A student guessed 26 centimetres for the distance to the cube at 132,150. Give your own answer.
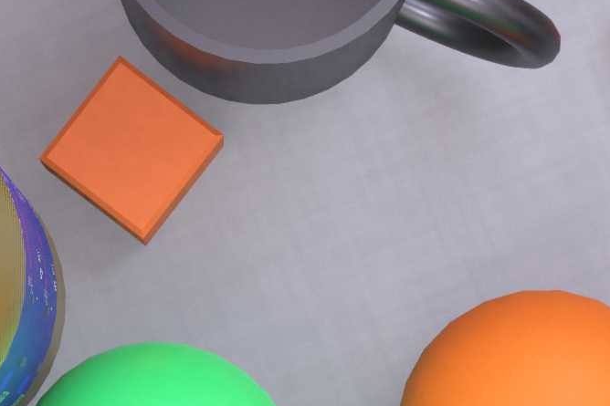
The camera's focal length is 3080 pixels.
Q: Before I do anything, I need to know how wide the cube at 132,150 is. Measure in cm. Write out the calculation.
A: Distance ≈ 71.3 cm
Endpoints: (78, 108), (187, 192)
Span in pixels = √((187 − 78)² + (192 − 108)²) = 138 px
Actual span = distance × span in pixels / focal length = 71.3 × 138 / 3080 = 3.2 cm
